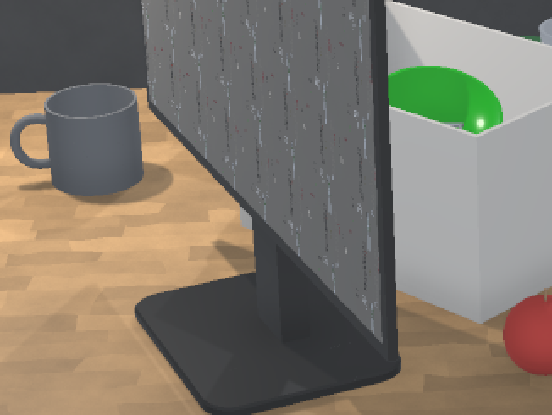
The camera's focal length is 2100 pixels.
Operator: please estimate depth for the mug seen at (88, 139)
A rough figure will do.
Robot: 2 metres.
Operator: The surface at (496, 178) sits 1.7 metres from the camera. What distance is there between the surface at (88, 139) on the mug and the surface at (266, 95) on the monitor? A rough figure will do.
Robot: 0.4 metres.
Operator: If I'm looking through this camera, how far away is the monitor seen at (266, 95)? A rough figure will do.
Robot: 1.6 metres.
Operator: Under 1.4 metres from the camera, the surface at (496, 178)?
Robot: No.
